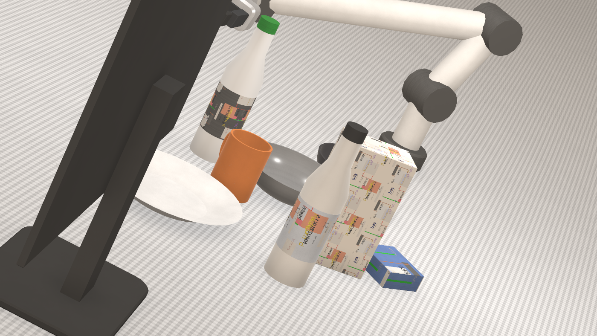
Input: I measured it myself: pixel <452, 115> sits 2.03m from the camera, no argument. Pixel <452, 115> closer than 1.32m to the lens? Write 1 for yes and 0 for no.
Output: 0
